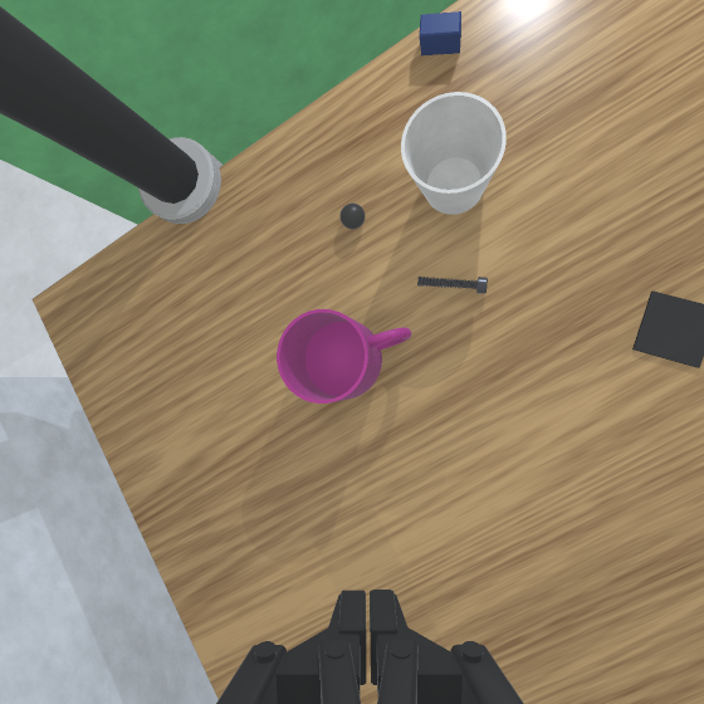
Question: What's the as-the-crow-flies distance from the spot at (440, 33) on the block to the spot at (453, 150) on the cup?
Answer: 0.108 metres

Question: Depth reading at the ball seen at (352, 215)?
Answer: 0.49 metres

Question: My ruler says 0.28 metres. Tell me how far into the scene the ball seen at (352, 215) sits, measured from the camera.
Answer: 0.28 metres

